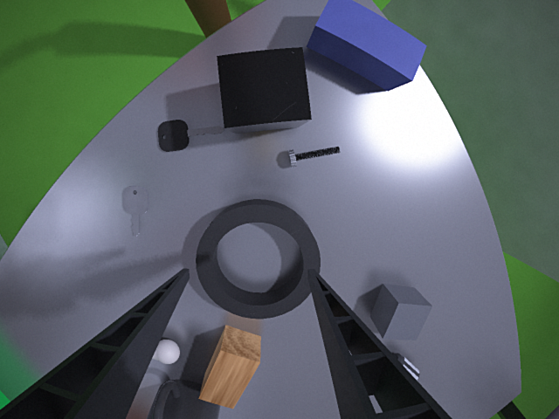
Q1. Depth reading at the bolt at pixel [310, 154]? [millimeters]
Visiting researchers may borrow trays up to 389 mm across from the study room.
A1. 230

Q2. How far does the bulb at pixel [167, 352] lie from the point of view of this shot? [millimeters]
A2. 250

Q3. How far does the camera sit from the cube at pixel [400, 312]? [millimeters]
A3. 233

